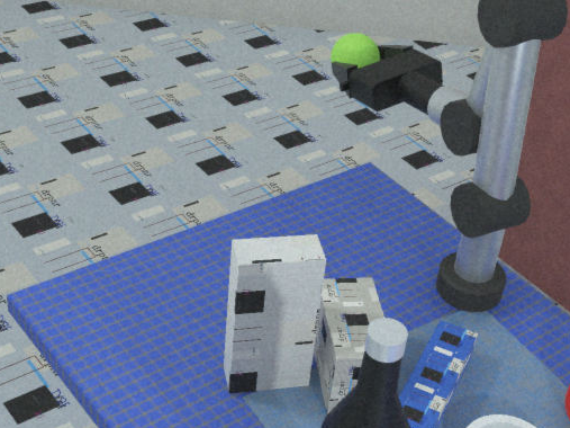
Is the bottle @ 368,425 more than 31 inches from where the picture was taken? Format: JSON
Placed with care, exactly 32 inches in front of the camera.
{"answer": true}
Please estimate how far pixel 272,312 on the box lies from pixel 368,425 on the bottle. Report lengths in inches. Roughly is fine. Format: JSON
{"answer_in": 11}
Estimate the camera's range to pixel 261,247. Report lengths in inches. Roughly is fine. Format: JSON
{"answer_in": 41}
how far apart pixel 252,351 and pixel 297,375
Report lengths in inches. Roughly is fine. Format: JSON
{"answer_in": 3}
